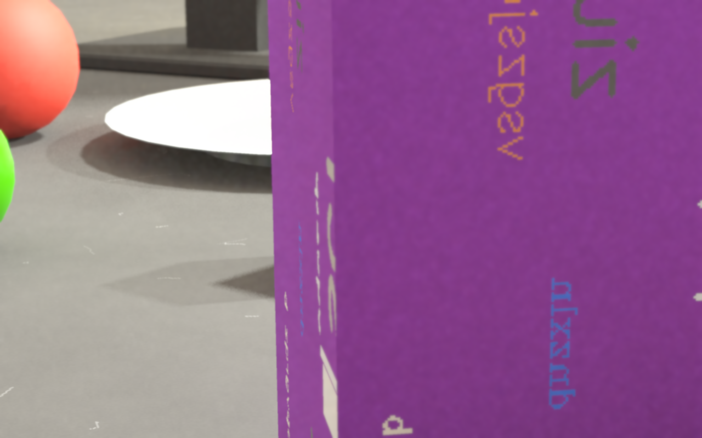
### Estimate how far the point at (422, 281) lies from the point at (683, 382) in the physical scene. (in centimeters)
4.7 cm.

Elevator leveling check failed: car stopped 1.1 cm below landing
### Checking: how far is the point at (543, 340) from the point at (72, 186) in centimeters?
38.9 cm.

